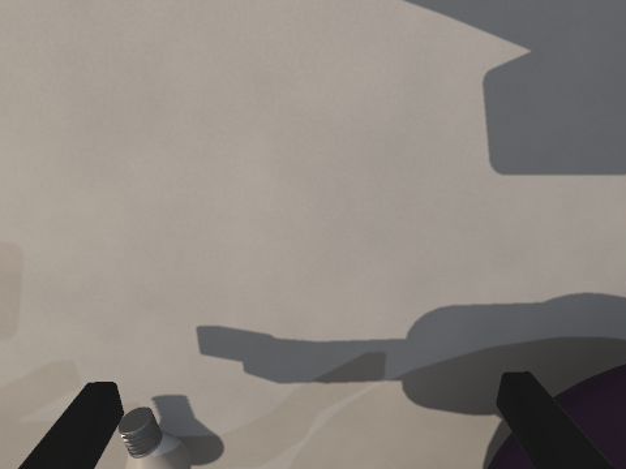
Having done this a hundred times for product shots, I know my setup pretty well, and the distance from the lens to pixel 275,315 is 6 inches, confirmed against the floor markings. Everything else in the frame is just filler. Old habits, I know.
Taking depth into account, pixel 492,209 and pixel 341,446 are 5.1 inches apart.
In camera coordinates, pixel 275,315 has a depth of 6 inches.
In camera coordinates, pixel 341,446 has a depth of 7.1 inches.
